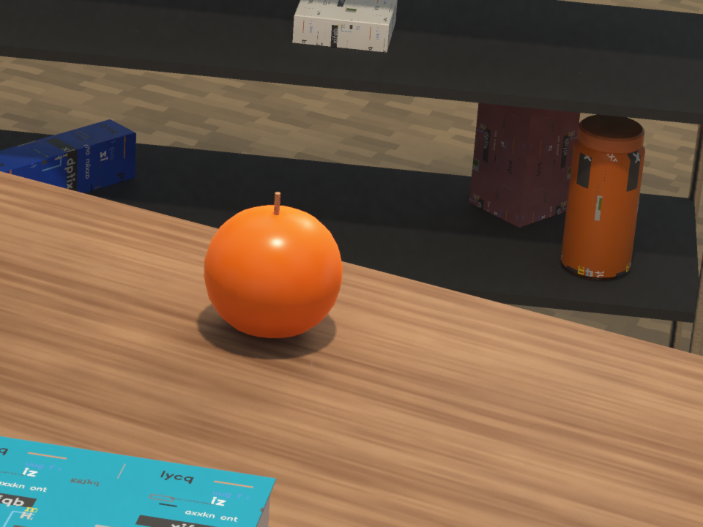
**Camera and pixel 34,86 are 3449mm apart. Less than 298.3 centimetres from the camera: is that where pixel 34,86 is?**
Nope.

